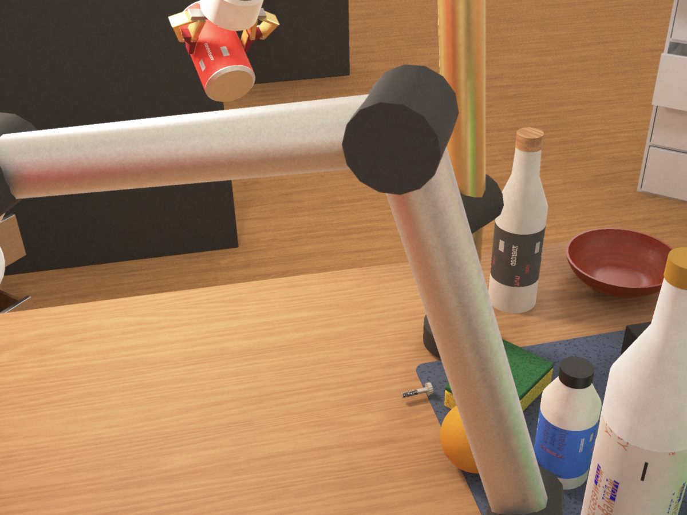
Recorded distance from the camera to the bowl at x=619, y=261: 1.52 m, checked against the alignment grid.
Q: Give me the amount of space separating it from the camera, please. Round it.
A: That's 1.52 m.
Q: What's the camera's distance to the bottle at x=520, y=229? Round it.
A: 1.32 m.
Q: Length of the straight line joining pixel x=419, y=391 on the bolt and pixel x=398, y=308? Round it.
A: It comes to 0.23 m.
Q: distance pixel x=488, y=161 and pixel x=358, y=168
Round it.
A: 3.33 m
